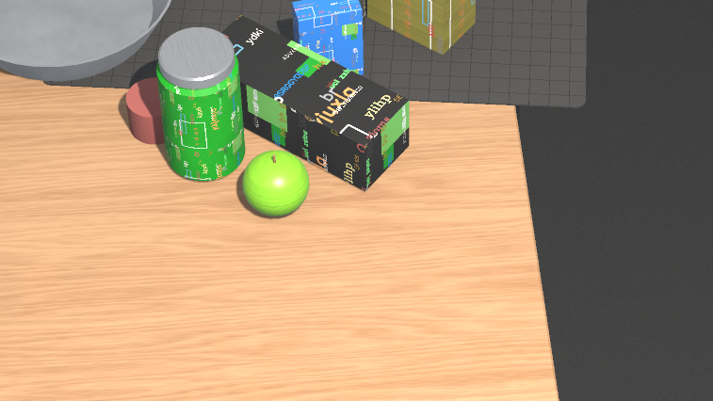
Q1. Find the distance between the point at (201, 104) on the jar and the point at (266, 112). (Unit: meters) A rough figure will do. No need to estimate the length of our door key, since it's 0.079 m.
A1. 0.1 m

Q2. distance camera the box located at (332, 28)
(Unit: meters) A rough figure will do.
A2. 2.3 m

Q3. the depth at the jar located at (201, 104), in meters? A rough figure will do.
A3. 2.2 m

